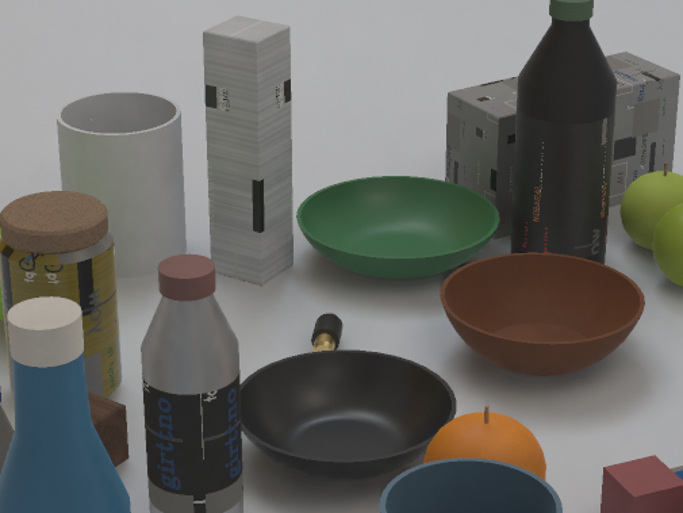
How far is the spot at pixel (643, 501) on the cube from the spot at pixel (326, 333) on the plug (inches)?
~11.1 inches
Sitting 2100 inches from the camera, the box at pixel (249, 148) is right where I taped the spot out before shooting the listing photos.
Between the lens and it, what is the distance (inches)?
2100 inches can't be right. It looks like about 49.8 inches.
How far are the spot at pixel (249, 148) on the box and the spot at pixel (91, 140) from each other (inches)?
Somewhere around 4.3 inches.
